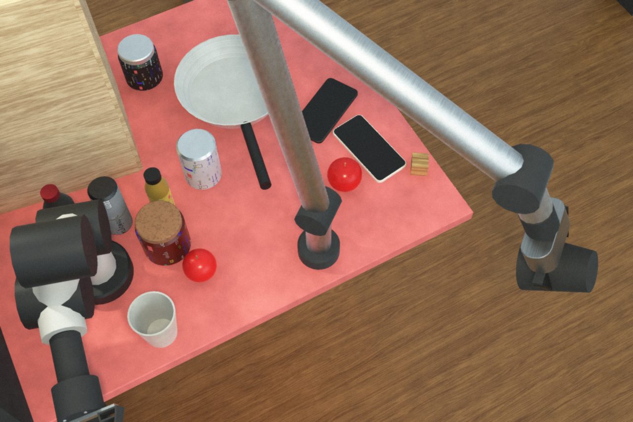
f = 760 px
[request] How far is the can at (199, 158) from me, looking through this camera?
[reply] It's roughly 55.4 inches from the lens.
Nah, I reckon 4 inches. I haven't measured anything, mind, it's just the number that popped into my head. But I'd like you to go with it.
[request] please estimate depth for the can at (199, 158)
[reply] 55.4 inches or so.
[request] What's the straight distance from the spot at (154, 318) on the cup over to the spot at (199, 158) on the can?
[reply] About 11.9 inches.
